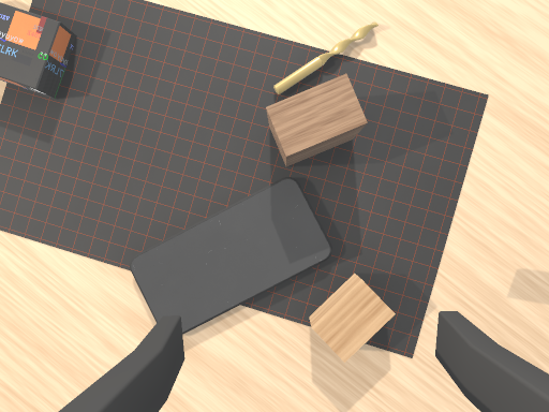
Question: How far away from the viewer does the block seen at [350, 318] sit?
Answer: That's 221 mm.

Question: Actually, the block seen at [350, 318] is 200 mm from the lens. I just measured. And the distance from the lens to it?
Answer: It's 200 mm.

